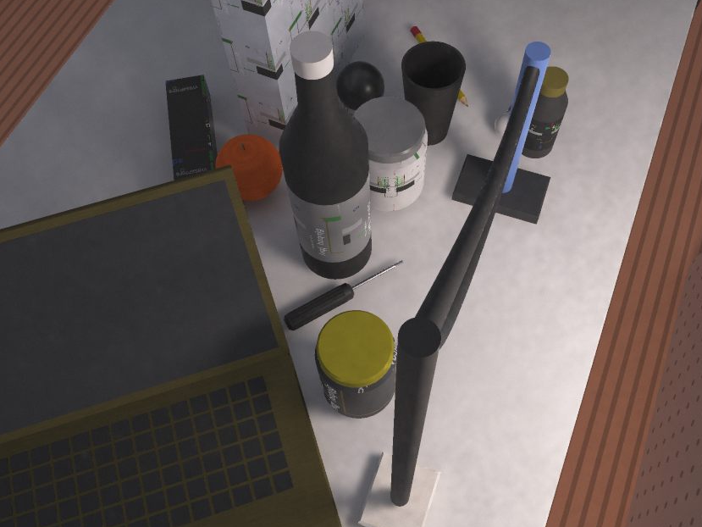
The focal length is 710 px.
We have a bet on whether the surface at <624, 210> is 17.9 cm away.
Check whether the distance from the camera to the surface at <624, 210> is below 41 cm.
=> Nope.
